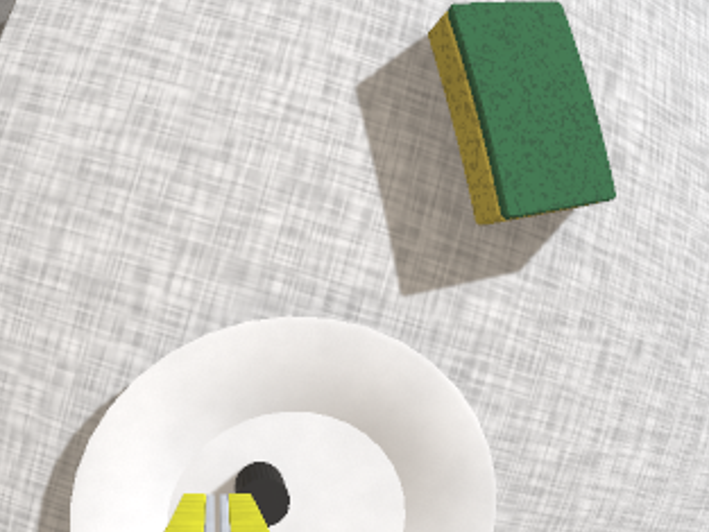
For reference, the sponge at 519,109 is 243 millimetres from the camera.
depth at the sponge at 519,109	243 millimetres.
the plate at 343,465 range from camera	247 millimetres.
